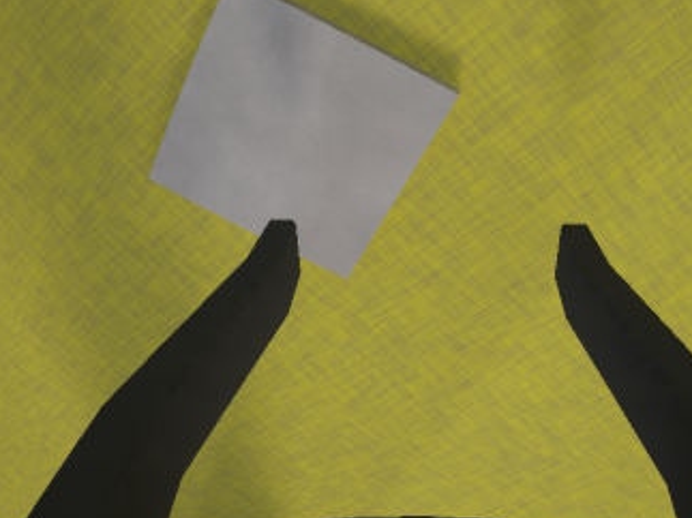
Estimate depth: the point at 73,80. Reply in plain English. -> The point at 73,80 has a depth from the camera of 19.2 cm.
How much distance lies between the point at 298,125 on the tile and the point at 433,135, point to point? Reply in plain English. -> Taking depth into account, the point at 298,125 on the tile and the point at 433,135 are 3.8 cm apart.
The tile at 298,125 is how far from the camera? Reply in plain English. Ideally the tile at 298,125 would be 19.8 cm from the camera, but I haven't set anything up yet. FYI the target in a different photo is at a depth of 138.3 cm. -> The range from the camera to the tile at 298,125 is 18.4 cm.
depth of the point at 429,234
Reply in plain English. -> The z-distance from the camera to the point at 429,234 is 20.2 cm.
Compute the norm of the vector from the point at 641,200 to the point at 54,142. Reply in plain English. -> A string stretched from the point at 641,200 to the point at 54,142 would measure 18.8 cm.
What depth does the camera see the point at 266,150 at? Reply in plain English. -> The point at 266,150 is at a depth of 19 cm.
